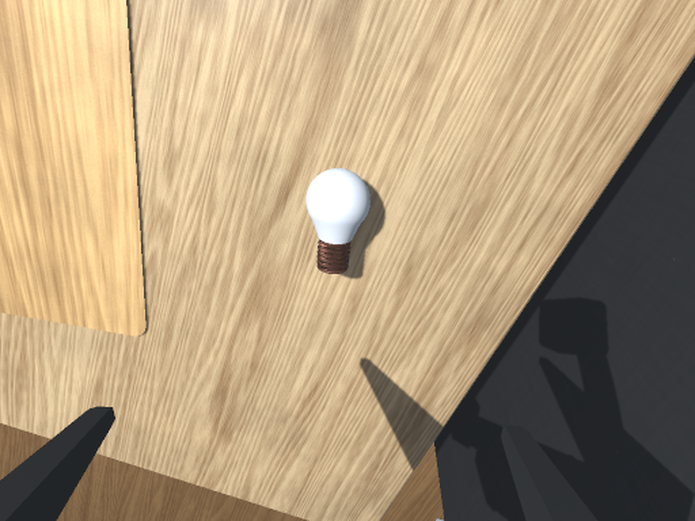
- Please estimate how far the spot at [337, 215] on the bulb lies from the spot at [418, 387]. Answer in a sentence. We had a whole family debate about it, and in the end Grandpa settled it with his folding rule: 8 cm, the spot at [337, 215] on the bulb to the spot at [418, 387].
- Taking depth into account, the spot at [337, 215] on the bulb and the spot at [418, 387] are 8 cm apart.
